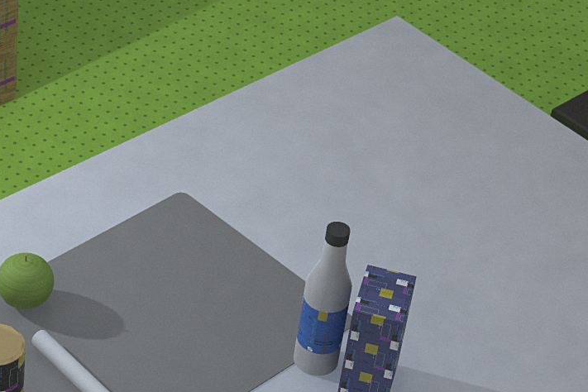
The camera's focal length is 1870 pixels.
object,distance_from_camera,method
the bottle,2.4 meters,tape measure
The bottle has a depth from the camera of 2.4 meters.
